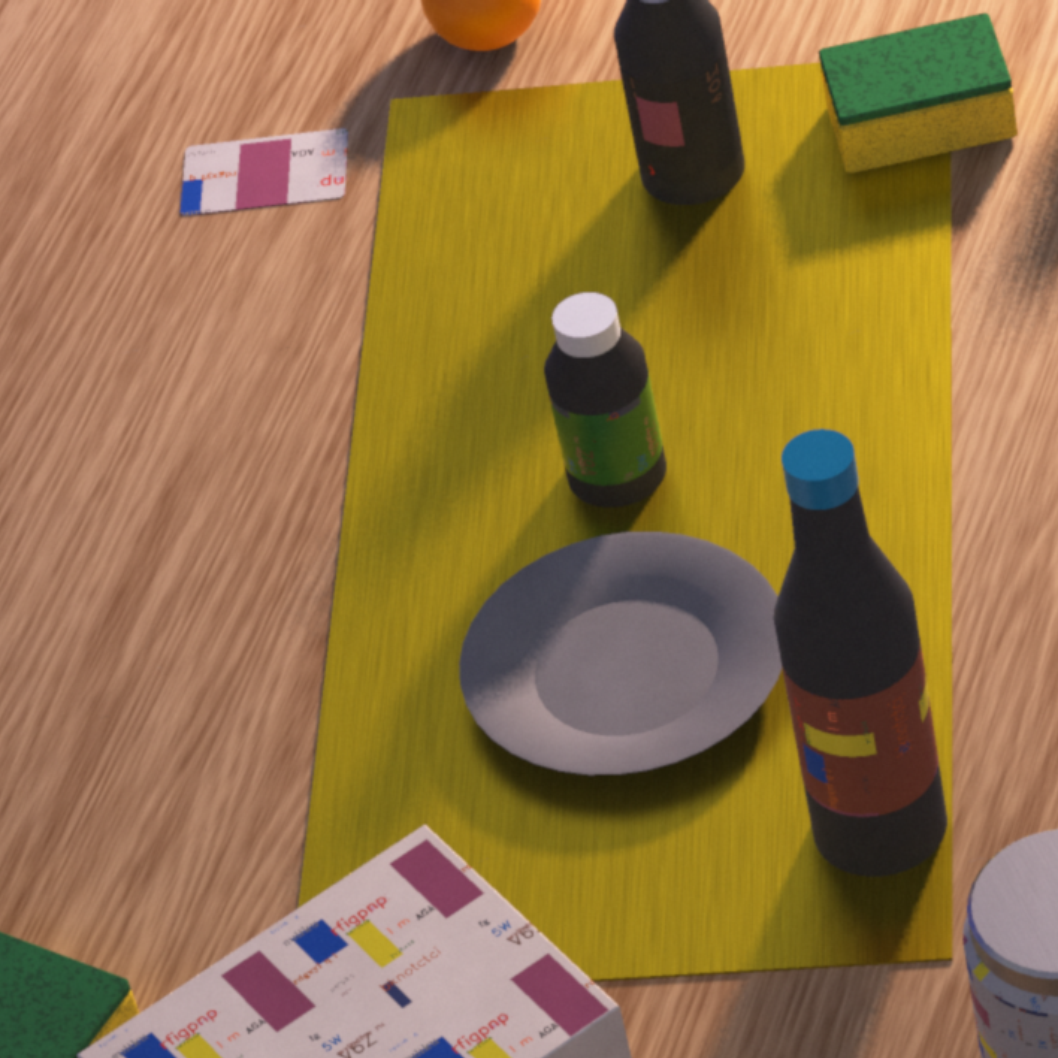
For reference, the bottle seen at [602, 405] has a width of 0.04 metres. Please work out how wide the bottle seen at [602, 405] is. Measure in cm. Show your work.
Real size = 4.0 cm (your figure)
There's nothing to calculate: the width is 4.0 cm.
